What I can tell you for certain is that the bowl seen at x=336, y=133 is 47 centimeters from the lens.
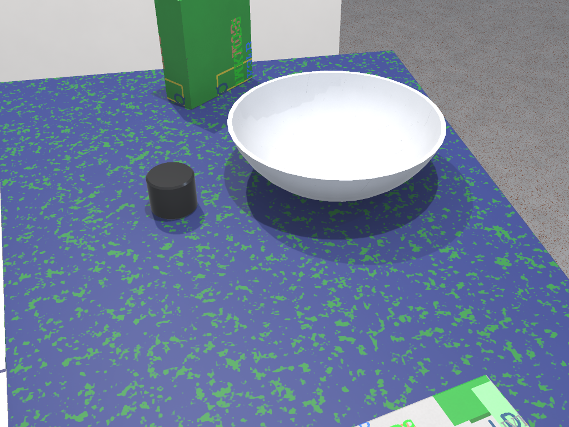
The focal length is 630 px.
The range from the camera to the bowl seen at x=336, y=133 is 47 centimeters.
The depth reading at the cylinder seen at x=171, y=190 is 38.5 centimeters.
